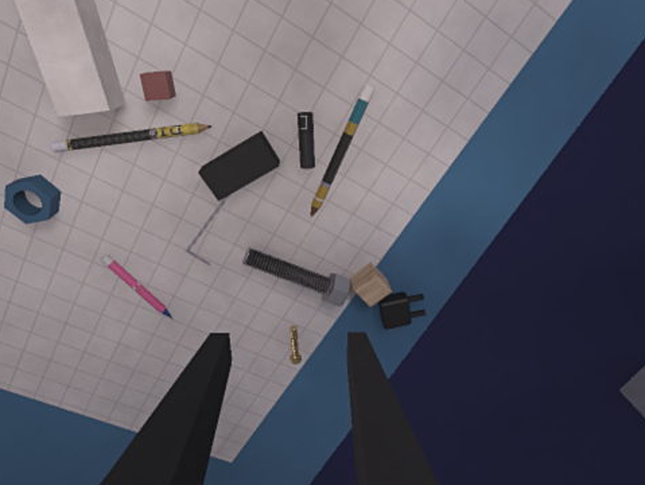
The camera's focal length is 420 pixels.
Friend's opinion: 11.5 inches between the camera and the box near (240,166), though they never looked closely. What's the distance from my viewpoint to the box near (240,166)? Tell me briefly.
Maybe 15 inches.

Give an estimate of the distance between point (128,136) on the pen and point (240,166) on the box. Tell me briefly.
Around 4 inches.

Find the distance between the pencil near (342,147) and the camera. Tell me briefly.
About 15.5 inches from the camera.

